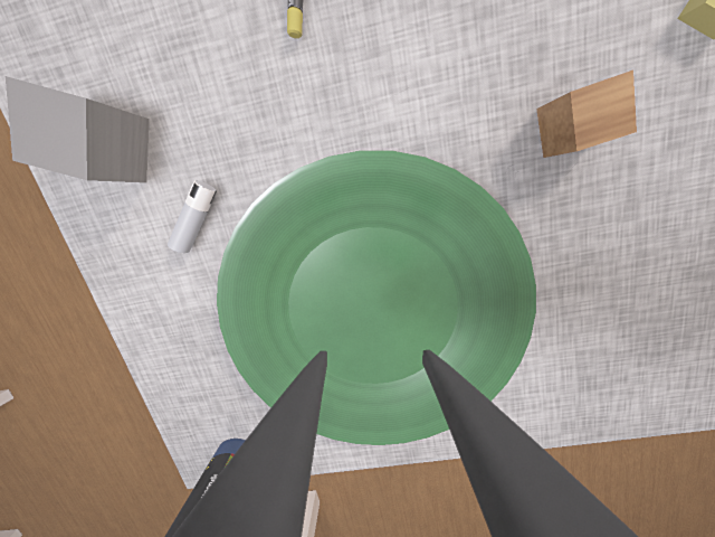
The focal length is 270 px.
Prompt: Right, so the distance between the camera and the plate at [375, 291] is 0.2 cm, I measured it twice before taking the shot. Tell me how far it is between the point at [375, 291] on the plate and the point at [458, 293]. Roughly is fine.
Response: Approximately 0.06 m

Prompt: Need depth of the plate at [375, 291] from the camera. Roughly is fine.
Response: That 0.2 cm doesn't fit this picture. I'd estimate 0.2 m.

